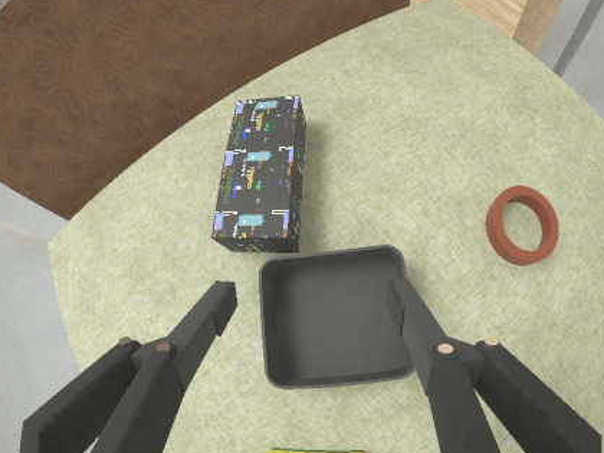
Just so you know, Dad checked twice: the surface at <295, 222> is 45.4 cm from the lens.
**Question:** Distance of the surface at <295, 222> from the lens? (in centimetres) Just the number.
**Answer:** 45.4

